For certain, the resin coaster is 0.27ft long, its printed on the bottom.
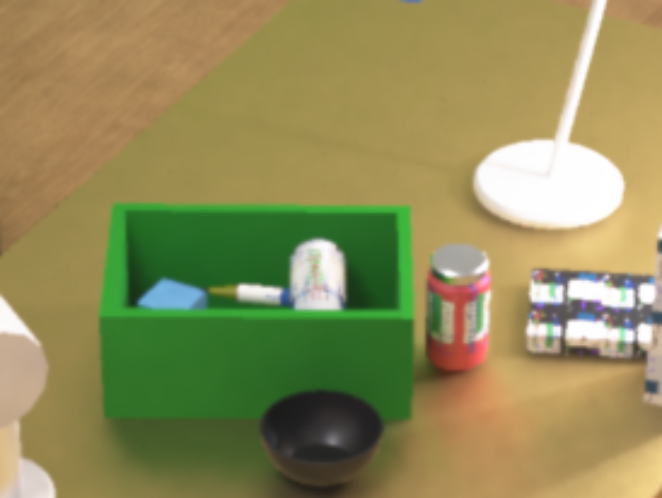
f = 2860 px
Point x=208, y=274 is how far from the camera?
9.6ft.
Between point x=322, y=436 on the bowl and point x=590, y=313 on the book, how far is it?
1.1ft.
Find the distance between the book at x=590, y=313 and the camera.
9.6ft.
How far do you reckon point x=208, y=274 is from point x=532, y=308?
1.1ft.
